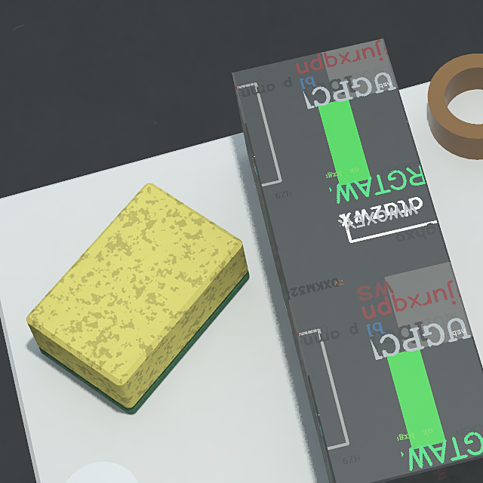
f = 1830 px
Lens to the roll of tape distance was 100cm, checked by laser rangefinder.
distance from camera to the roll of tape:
100cm
